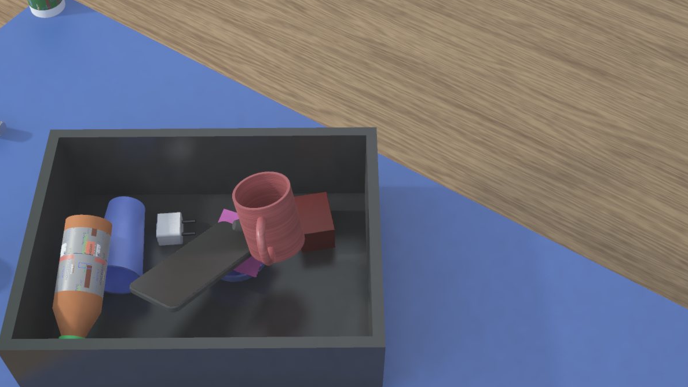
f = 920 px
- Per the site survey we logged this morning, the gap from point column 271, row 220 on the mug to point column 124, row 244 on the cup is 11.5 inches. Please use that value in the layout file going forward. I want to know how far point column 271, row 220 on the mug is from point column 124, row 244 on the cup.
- 11.5 inches
